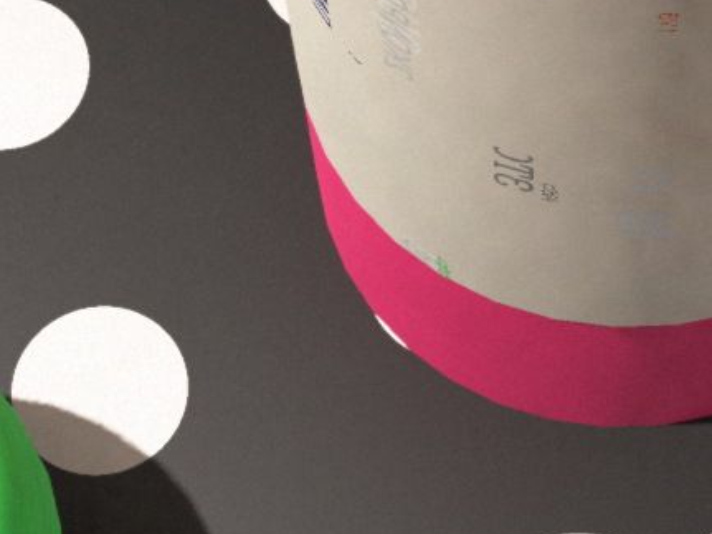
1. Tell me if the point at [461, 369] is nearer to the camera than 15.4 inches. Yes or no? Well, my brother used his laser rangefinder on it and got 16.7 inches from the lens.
No.
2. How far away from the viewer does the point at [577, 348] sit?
15.6 inches.
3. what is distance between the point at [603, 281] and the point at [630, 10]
3.2 inches.
